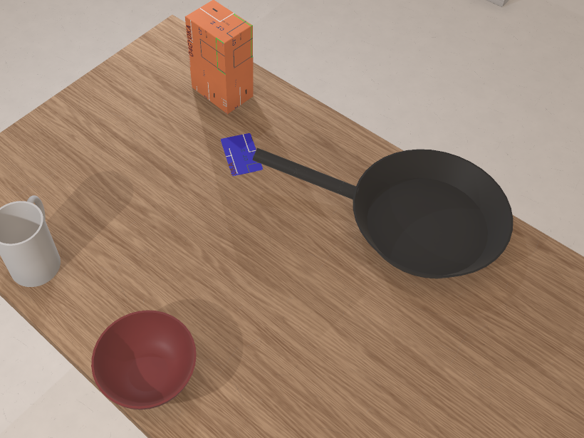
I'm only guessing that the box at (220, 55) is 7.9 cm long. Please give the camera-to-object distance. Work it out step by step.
True span ≈ 19.3 cm
Endpoints: (216, 2), (227, 113)
Span in the image = √((227 - 216)² + (113 - 2)²) = 112 px
Focal length ≈ 710 px
Depth = focal length · true span / span in the image = 710 · 19.3 / 112 = 122.3 cm
